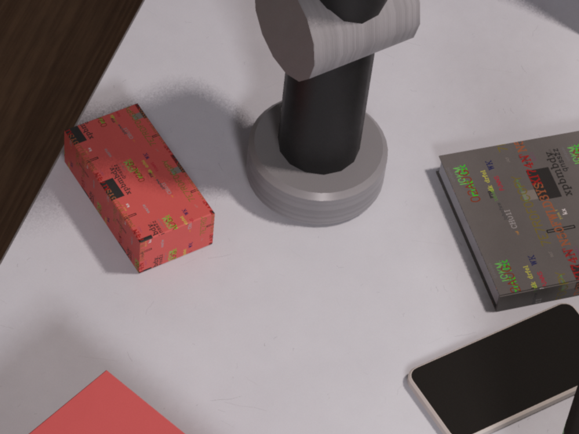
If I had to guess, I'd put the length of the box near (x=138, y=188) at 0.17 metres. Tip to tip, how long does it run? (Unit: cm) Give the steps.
Distance from the camera ≈ 157.9 cm
Endpoints: (94, 119), (184, 254)
Size in pixels = sqrt((184 - 94)^2 + (254 - 119)^2) = 162 px
Focal length ≈ 2190 px
Actual size = distance from the camera * size in pixels / focal length = 157.9 * 162 / 2190 = 11.7 cm
